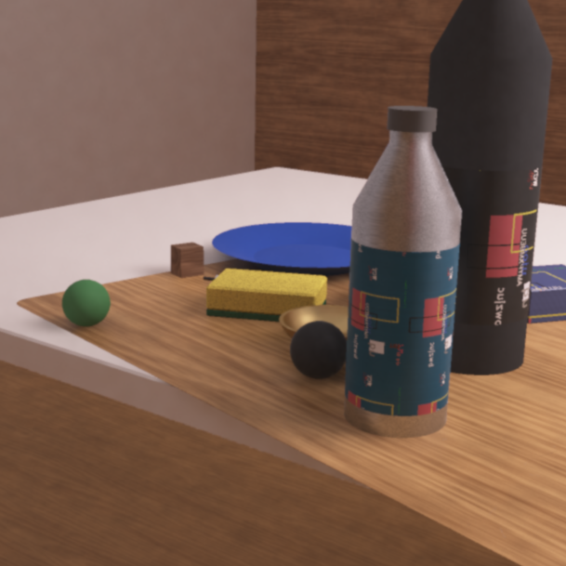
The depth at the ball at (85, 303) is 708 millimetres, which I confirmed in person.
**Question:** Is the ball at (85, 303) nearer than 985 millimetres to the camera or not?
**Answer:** yes

